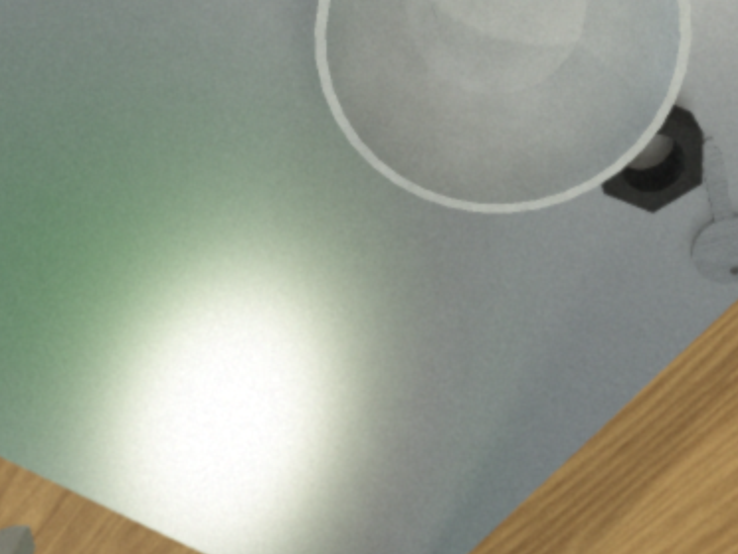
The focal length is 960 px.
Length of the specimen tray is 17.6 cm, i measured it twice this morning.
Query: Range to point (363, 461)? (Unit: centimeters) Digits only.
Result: 40.3
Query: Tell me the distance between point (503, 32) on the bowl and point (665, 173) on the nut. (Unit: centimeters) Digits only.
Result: 7.3
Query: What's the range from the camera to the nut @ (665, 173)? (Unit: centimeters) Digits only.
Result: 31.2
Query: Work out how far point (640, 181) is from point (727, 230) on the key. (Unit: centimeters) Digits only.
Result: 4.1
